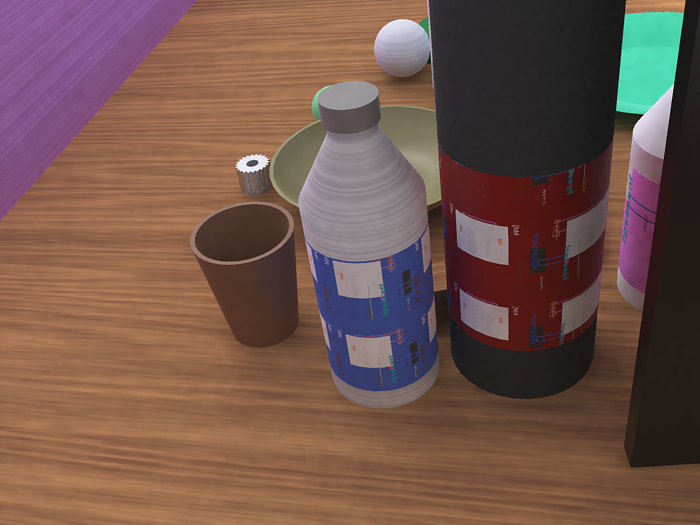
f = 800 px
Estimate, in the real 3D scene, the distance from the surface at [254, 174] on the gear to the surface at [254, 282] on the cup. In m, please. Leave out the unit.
0.199
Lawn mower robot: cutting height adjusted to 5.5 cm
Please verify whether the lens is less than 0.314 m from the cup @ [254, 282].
no
